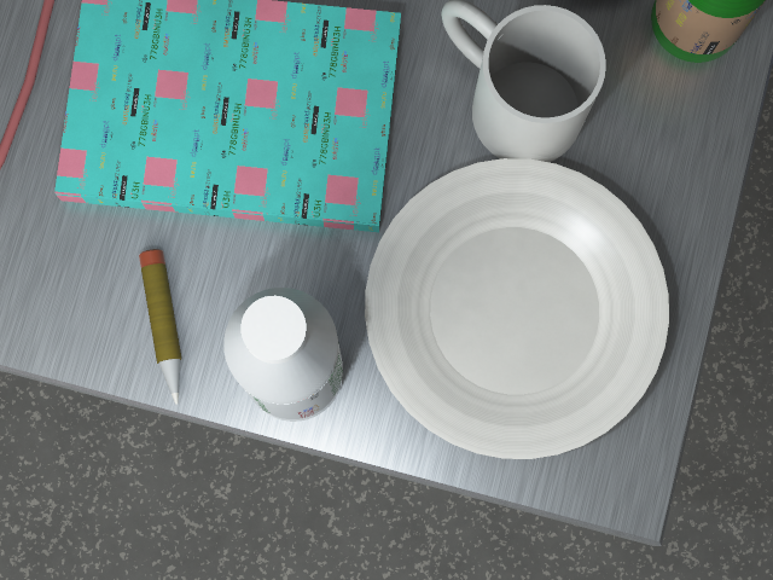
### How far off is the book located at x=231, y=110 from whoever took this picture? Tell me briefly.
Estimated at 0.861 metres.

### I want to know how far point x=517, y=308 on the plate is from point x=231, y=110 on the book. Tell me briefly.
About 0.202 metres, straight-line.

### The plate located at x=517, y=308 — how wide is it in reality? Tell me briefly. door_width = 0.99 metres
0.172 metres, roughly.

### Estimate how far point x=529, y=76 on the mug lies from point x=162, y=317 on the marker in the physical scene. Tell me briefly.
Somewhere around 0.258 metres.

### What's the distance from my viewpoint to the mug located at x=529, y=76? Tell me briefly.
Somewhere near 0.881 metres.

